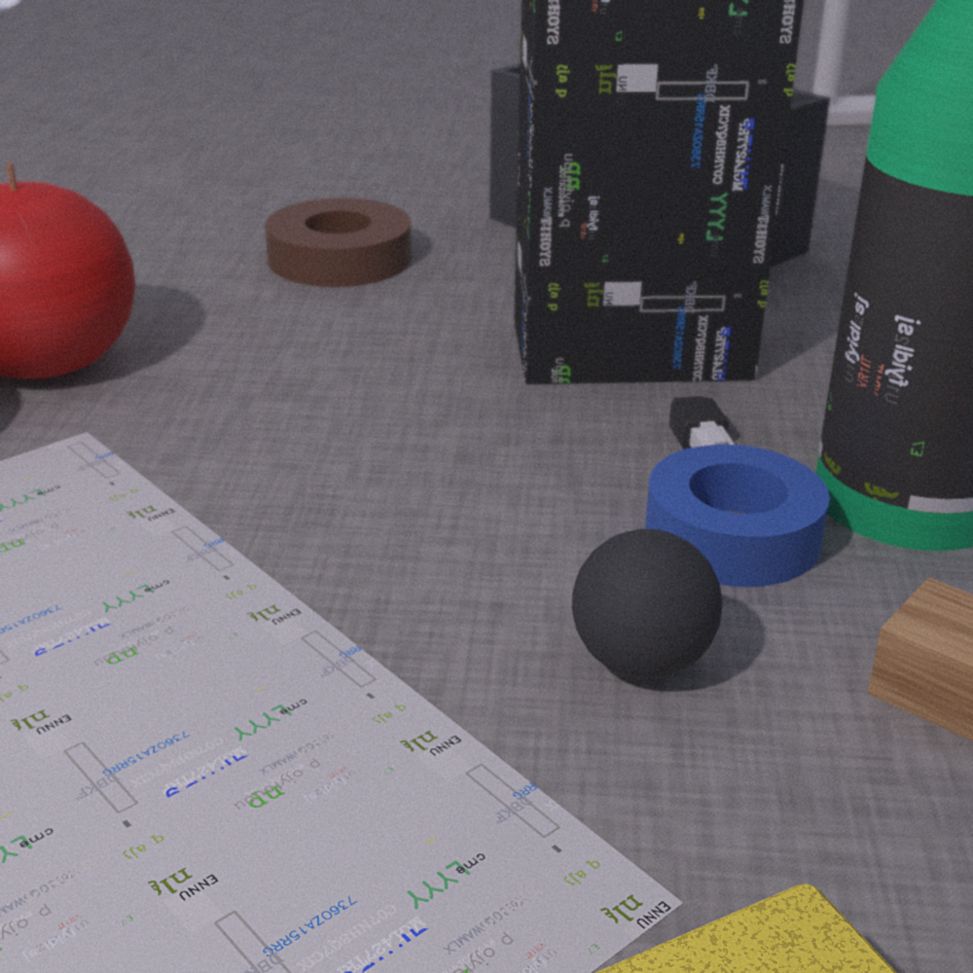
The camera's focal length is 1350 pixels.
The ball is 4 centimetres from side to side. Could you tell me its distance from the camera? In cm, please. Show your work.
Real size ≈ 4.0 cm (from the question)
Edge pixels: (593, 550), (700, 657)
Size in pixels = √((700 - 593)² + (657 - 550)²) = 151 px
Distance from the camera = focal length · real size / size in pixels = 1350 · 4.0 / 151 = 35.8 cm
